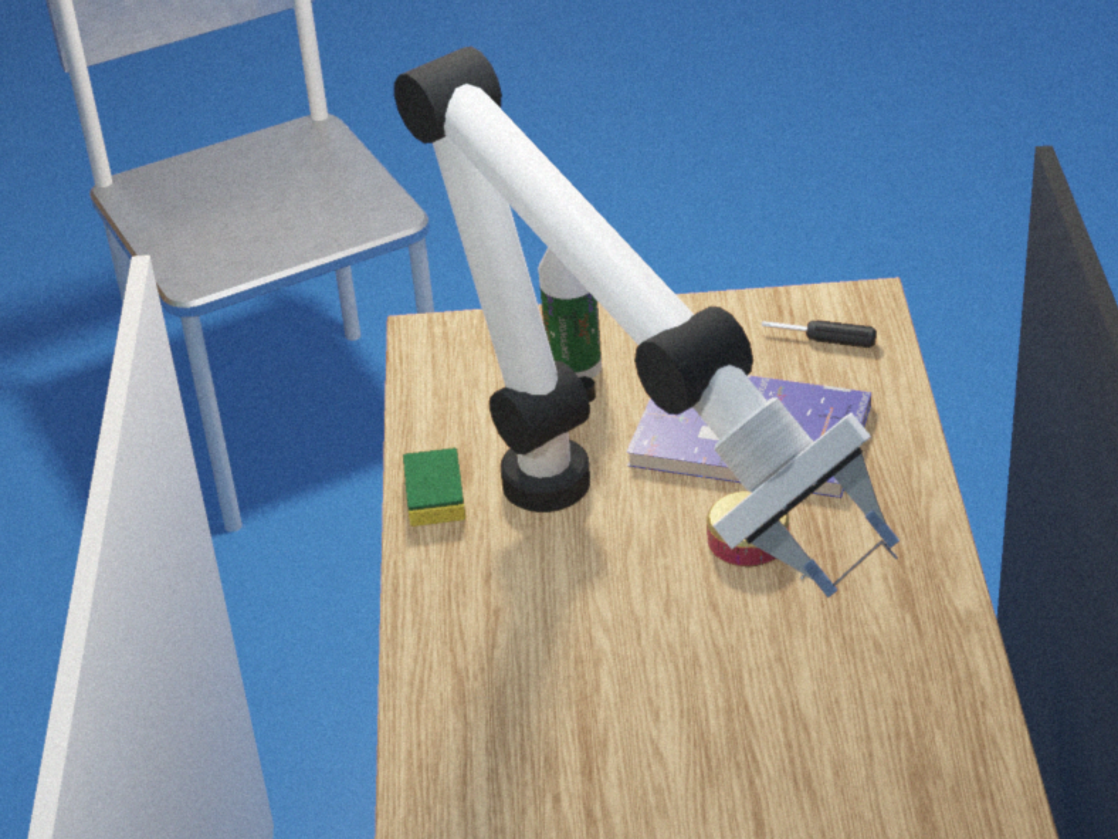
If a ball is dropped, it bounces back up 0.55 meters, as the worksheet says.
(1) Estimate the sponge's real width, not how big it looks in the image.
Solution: 0.06 meters
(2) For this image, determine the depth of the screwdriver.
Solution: 2.56 meters
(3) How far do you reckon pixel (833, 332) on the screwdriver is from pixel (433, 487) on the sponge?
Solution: 0.51 meters
